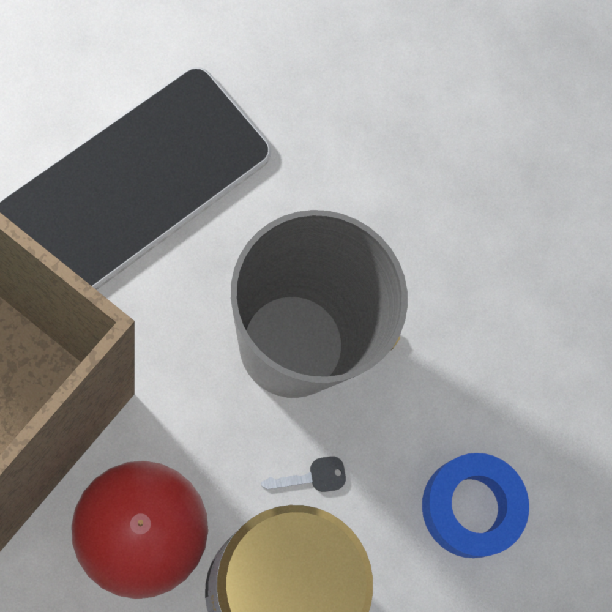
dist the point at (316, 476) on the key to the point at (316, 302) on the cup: 101 mm
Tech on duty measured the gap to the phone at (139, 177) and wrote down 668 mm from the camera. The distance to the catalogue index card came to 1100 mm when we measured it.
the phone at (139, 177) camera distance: 668 mm
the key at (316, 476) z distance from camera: 644 mm
